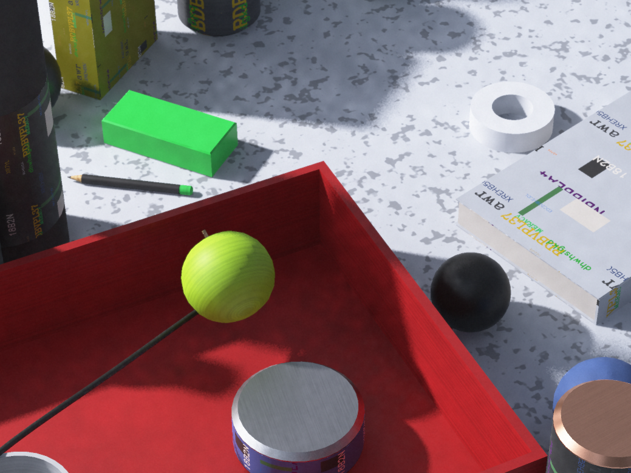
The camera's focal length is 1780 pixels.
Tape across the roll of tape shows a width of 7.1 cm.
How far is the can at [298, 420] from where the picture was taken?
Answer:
About 125.5 cm.
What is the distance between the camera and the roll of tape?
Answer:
About 152.2 cm.
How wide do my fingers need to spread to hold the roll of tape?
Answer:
7.1 cm.
